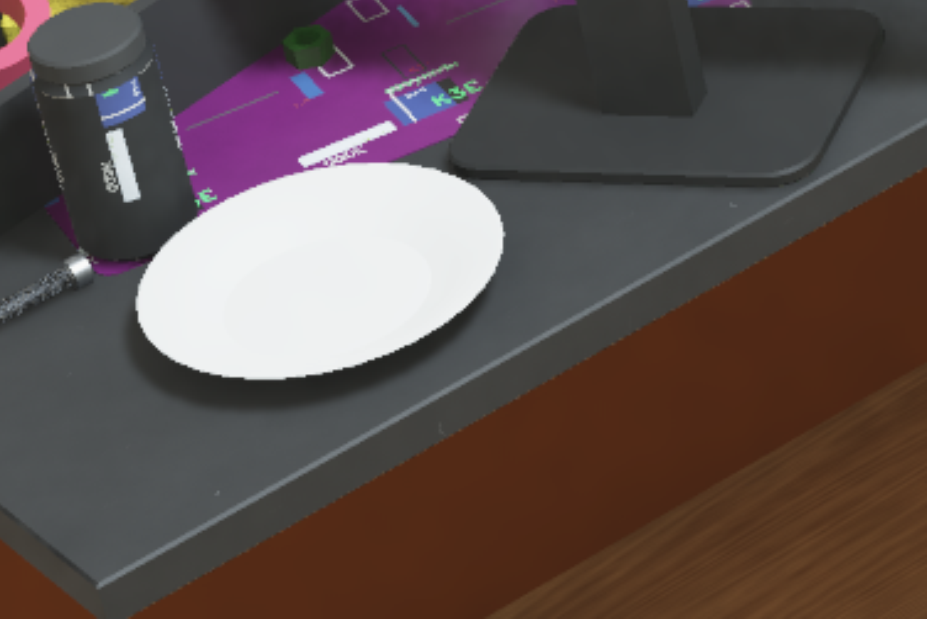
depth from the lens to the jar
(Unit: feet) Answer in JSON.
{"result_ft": 10.5}
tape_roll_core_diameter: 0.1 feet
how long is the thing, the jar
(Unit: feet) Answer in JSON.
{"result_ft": 0.5}
